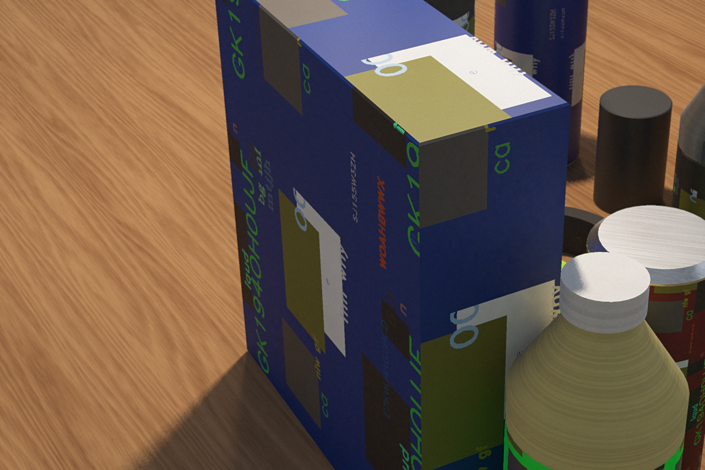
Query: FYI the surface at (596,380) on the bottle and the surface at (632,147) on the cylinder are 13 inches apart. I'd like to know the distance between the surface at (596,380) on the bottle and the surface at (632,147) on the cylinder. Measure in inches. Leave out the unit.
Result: 13
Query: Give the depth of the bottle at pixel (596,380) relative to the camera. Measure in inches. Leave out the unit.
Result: 19
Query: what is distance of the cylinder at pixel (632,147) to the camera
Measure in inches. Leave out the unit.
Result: 31
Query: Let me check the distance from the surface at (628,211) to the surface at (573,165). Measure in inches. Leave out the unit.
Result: 12
